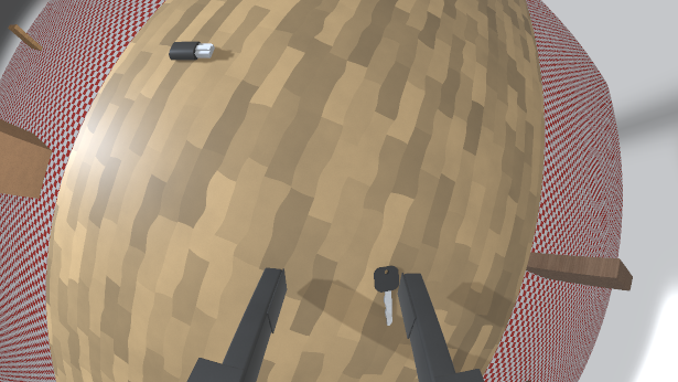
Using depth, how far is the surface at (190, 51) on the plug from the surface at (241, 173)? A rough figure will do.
~12 cm

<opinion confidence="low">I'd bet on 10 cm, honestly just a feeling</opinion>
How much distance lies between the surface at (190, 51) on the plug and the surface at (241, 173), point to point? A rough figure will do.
~12 cm

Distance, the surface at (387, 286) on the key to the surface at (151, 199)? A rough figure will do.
~21 cm

